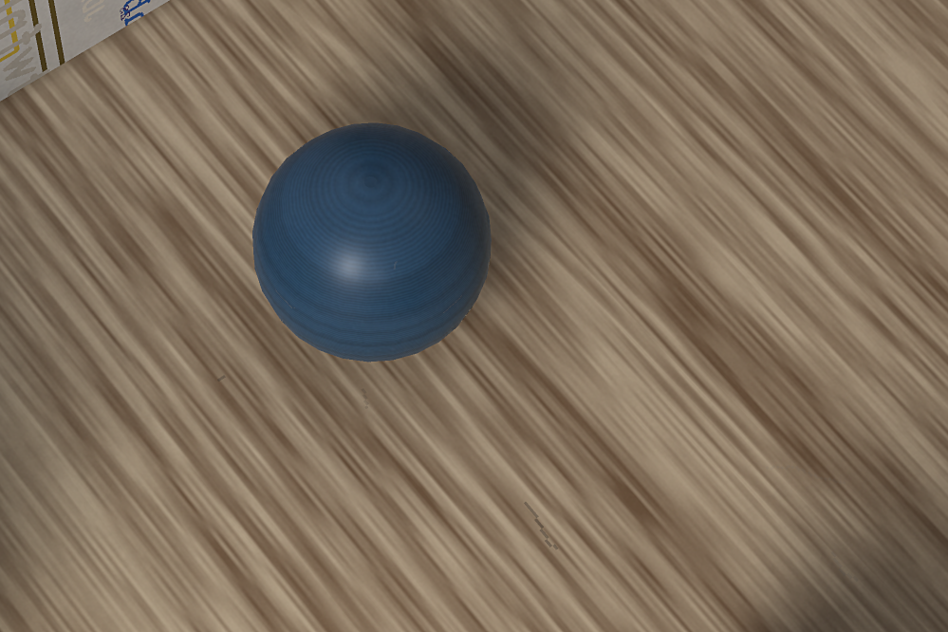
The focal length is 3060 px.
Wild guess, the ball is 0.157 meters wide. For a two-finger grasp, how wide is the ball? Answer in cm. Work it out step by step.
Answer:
Depth ≈ 42.3 cm
Opposite edges: (253, 250), (490, 234)
Span in the image = sqrt((490 - 253)^2 + (250 - 234)^2) = 238 px
Real span = depth * span in the image / focal length = 42.3 * 238 / 3060 = 3.3 cm
